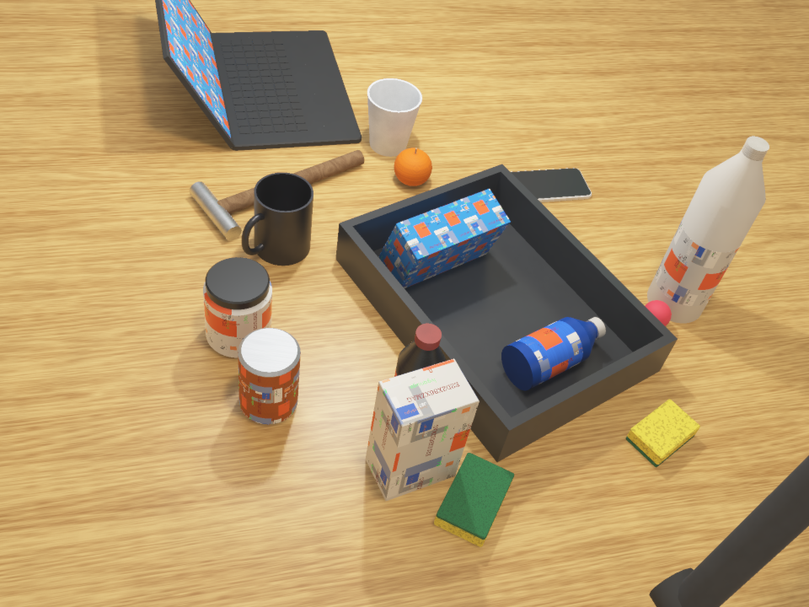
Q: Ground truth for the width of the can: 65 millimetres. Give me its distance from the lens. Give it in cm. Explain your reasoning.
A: True size ≈ 6.5 cm (as stated)
Endpoints: (238, 376), (298, 376)
Size in the image = 298 − 238 = 60 px
Focal length ≈ 910 px
Distance = focal length × true size / size in the image = 910 × 6.5 / 60 = 98.6 cm
